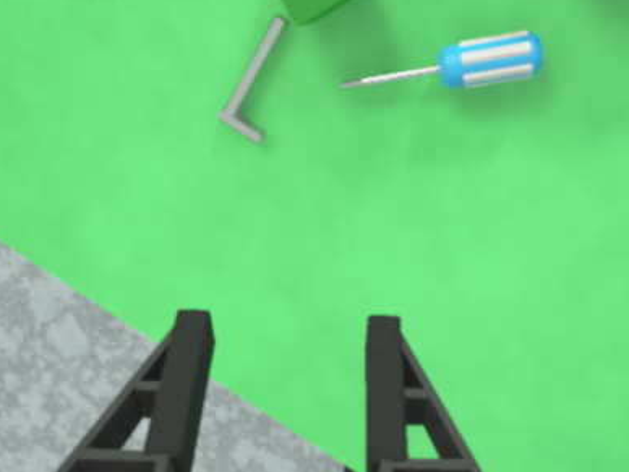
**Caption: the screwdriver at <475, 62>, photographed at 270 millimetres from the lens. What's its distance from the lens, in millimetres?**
270

